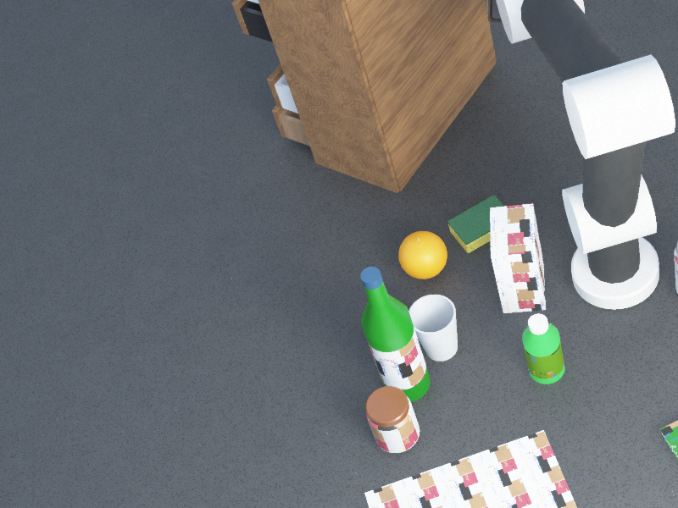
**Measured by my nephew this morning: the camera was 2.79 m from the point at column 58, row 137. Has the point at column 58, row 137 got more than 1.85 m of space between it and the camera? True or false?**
True.

